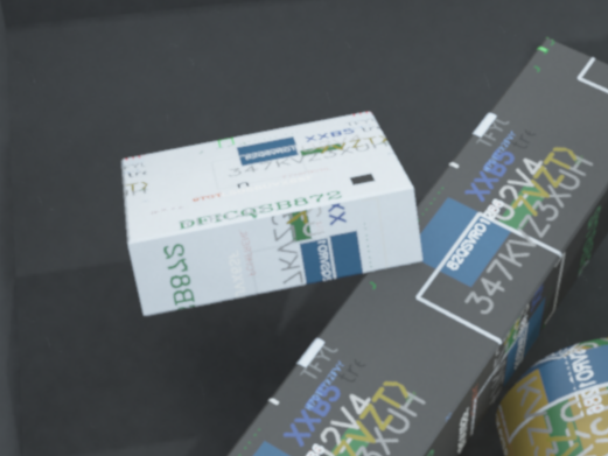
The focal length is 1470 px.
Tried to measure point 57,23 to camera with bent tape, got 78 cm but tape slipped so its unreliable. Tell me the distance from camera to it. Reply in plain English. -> It's 59.5 cm away.
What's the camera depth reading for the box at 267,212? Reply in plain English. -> Depth: 42.8 cm.
